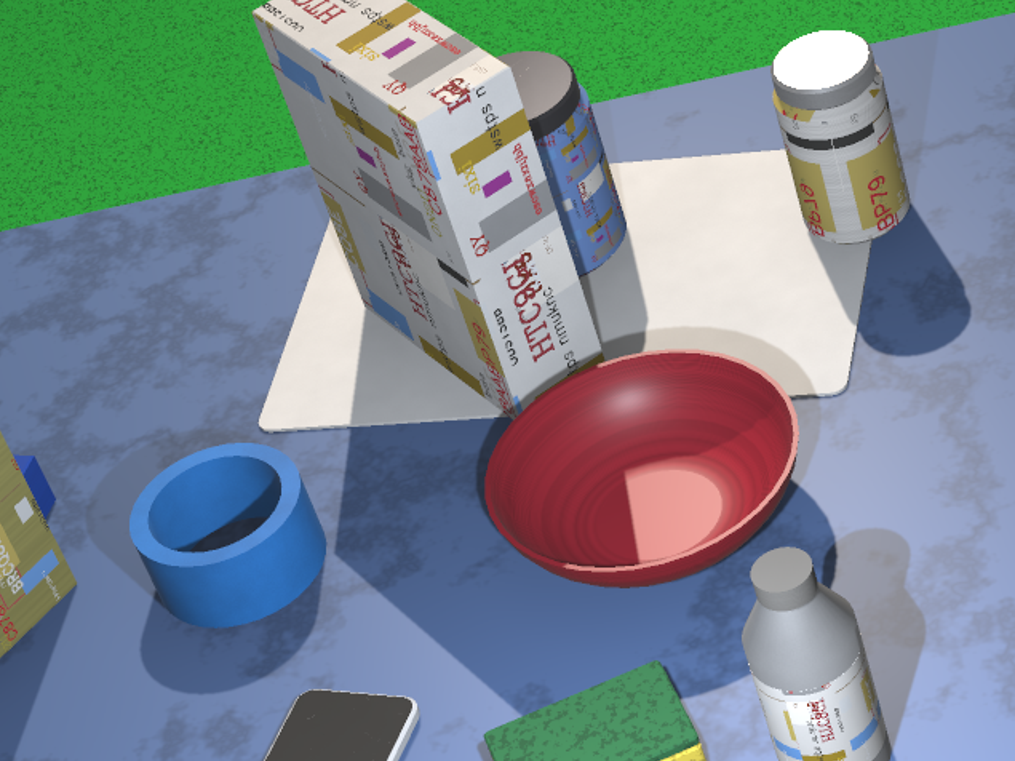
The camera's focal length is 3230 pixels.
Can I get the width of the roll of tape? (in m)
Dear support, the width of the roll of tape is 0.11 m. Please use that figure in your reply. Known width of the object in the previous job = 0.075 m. 0.11 m
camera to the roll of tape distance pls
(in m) about 2.02 m
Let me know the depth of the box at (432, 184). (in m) about 2 m
